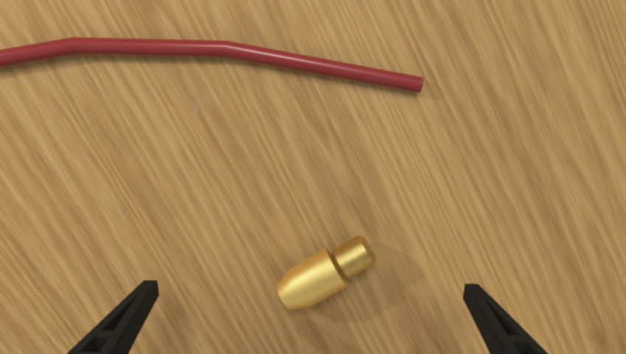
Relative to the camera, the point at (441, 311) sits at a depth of 181 mm.
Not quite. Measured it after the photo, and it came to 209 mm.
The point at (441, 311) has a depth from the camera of 209 mm.
